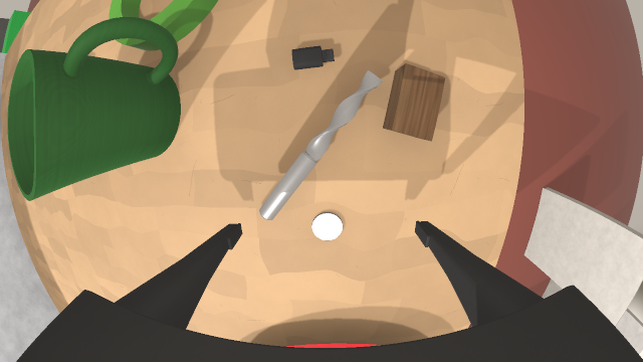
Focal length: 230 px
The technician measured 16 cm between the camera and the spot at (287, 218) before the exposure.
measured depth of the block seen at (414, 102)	11.5 cm
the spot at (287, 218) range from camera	16 cm
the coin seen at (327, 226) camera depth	15.8 cm
